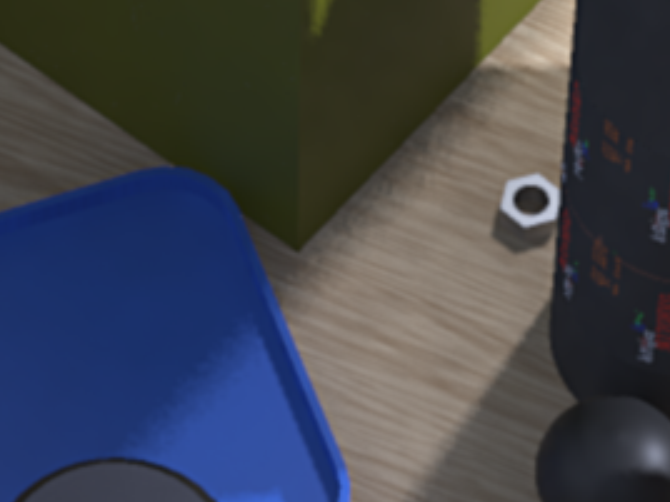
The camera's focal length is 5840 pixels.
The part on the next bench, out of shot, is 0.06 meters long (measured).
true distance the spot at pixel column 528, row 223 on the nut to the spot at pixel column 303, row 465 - 0.1 meters
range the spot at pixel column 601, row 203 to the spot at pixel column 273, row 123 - 0.12 meters
